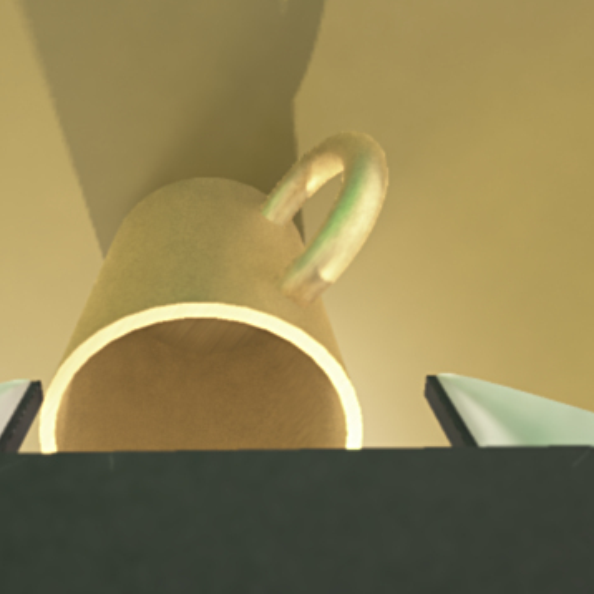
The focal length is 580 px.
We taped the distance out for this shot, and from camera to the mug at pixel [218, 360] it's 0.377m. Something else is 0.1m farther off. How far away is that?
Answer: 0.477m.
